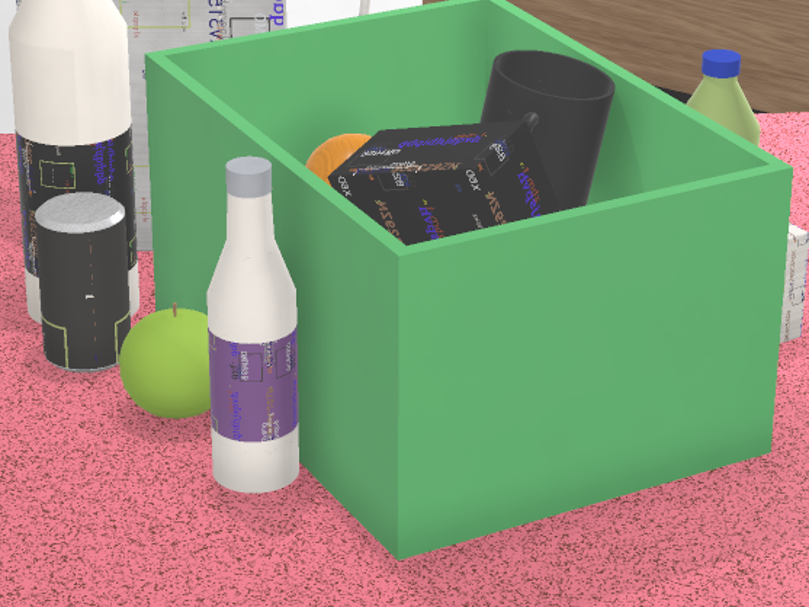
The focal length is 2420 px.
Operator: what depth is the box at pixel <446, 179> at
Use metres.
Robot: 1.65
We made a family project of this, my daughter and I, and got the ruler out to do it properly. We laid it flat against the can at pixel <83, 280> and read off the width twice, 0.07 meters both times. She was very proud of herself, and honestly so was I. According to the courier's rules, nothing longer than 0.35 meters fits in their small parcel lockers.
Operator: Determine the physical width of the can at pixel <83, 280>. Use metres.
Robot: 0.07
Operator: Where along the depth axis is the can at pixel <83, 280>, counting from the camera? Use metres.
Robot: 1.92
